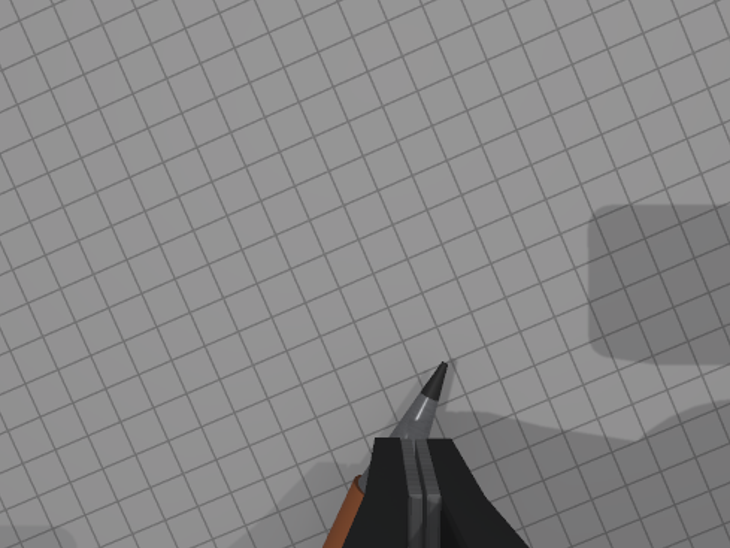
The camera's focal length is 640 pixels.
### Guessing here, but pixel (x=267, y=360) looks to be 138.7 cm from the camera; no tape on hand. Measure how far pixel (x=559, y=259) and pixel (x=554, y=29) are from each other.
5.6 cm

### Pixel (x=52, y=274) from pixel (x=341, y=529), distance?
9.5 cm

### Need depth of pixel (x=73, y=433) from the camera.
16.4 cm

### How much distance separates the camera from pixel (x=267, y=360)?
16.2 cm

